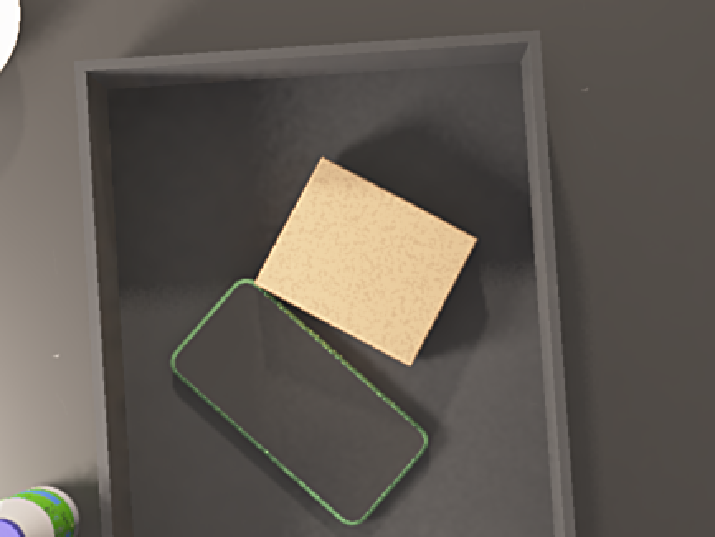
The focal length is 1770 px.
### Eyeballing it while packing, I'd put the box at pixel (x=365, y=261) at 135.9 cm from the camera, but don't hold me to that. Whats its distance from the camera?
102 cm

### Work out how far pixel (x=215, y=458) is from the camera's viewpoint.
104.9 cm

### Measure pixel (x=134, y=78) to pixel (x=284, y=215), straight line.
12 cm

